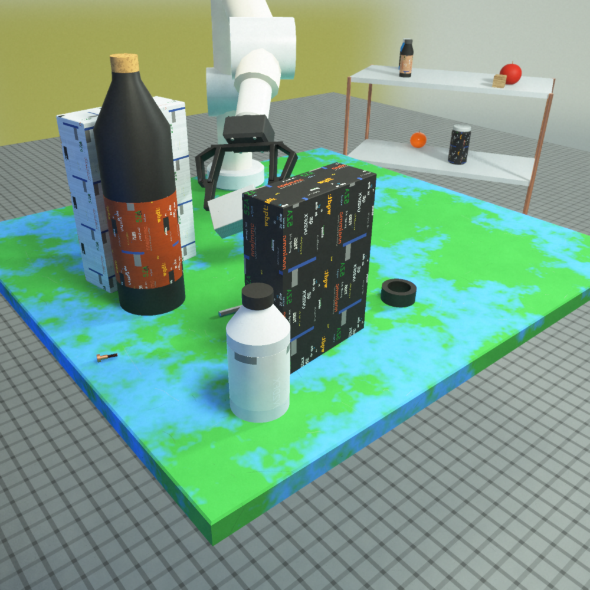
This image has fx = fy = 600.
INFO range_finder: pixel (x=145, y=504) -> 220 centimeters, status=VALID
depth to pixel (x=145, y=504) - 220 centimeters
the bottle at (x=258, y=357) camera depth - 73.6 centimeters
